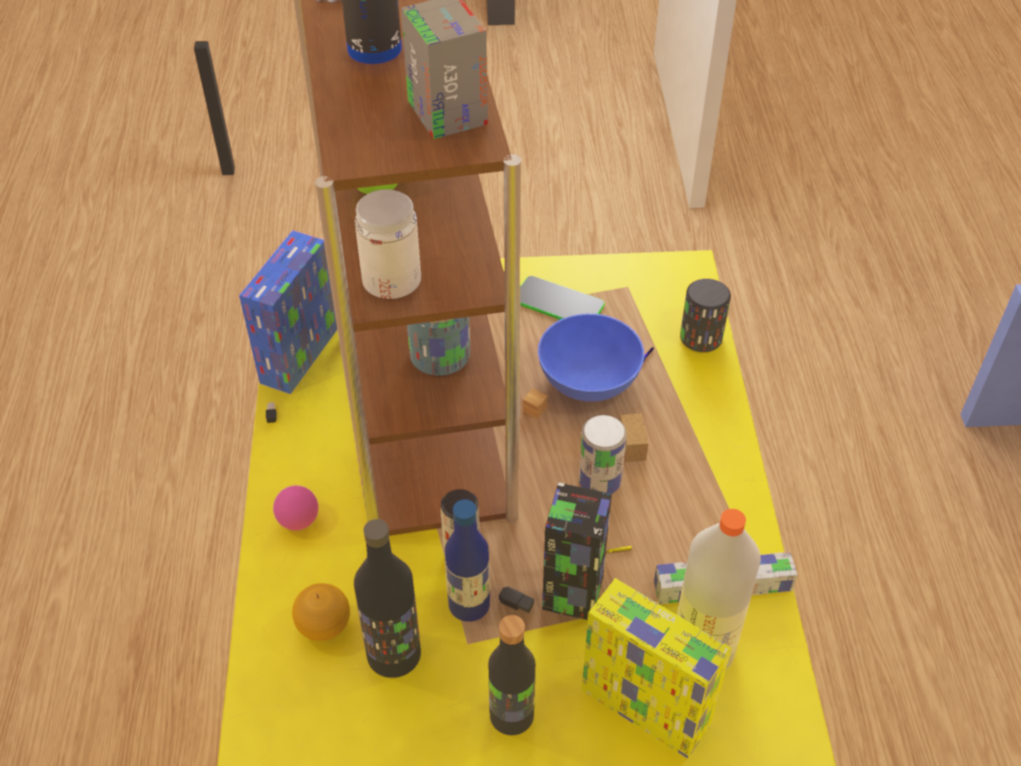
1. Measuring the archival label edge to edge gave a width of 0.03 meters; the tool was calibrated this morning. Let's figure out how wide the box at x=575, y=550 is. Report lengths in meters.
0.08 meters
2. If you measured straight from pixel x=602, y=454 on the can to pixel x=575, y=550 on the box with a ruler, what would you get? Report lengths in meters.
0.22 meters
